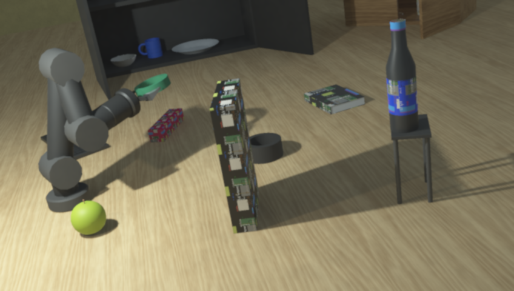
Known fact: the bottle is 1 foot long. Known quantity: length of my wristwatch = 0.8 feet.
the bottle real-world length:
1 foot
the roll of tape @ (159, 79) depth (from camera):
7.2 feet
